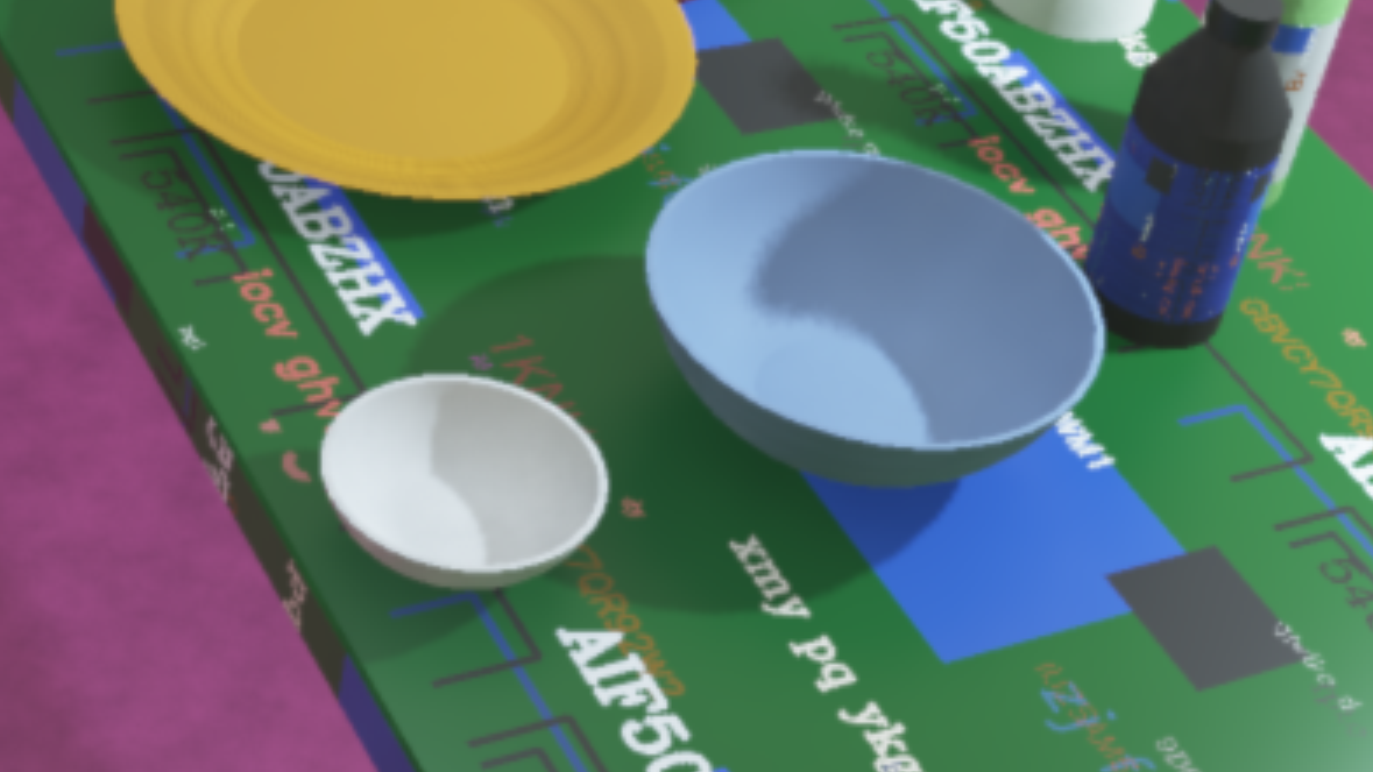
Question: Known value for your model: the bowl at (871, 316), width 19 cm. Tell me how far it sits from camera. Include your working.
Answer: True size = 19.0 cm (from the question)
Edges: (646, 246), (1081, 391)
Size in pixels = √((1081 − 646)² + (391 − 246)²) = 459 px
Focal length ≈ 3250 px
Depth = focal length × true size / size in pixels = 3250 × 19.0 / 459 = 134.5 cm
